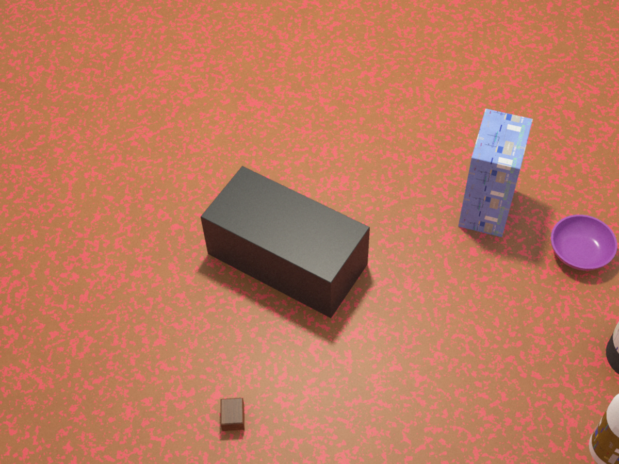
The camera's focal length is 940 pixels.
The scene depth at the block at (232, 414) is 1.2m.
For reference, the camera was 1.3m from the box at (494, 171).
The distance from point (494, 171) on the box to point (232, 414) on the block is 0.49m.
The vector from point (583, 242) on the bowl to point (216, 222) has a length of 0.55m.
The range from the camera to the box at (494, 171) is 1.3m.
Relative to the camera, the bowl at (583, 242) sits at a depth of 1.4m.
